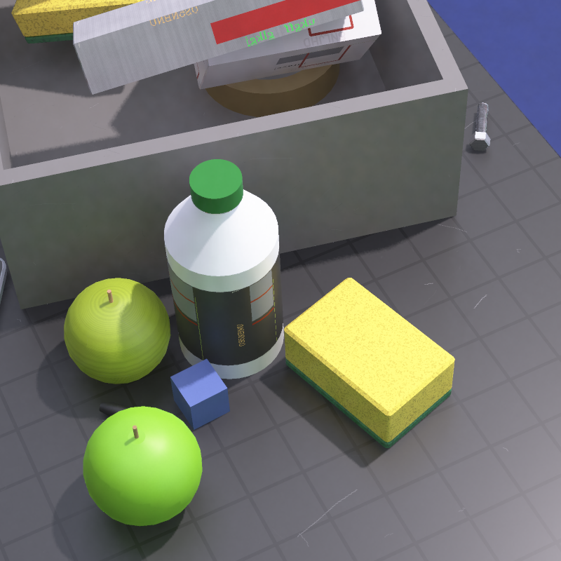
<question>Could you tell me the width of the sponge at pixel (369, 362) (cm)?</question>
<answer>~6.7 cm</answer>
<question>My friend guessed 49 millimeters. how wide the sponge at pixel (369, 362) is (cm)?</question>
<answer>~6.7 cm</answer>
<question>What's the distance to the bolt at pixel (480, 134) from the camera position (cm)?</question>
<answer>~102 cm</answer>
